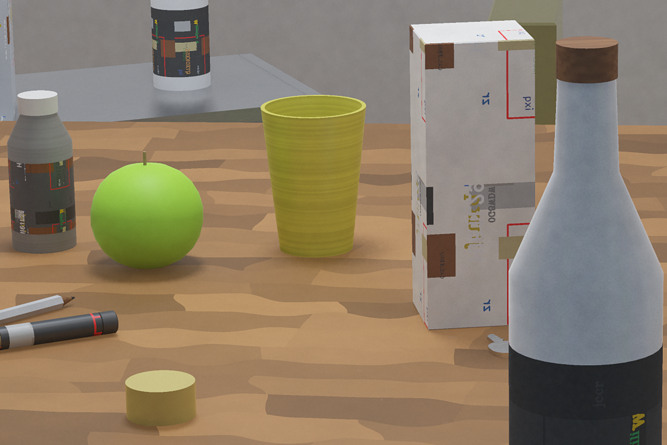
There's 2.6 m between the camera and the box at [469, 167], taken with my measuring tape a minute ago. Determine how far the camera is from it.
2.6 m

